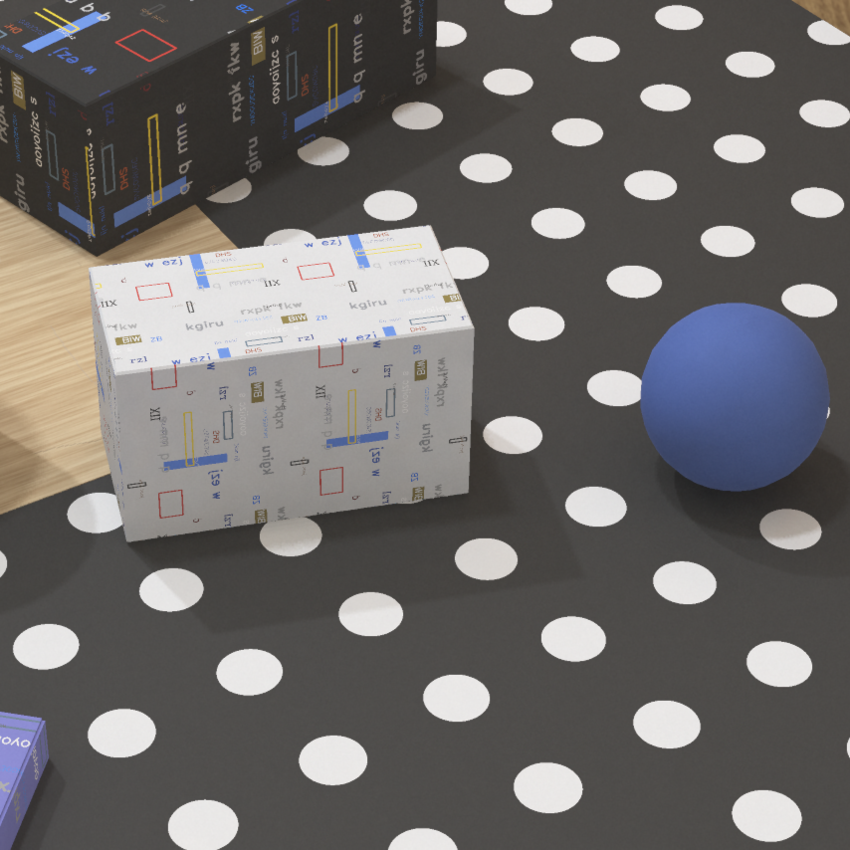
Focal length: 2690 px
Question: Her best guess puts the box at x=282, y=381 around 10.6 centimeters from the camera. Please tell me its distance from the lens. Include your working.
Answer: Real span ≈ 13.2 cm
Edge pixels: (98, 405), (472, 359)
Span in the image = √((472 − 98)² + (405 − 359)²) = 377 px
Distance = focal length × real span / span in the image = 2690 × 13.2 / 377 = 94.2 cm
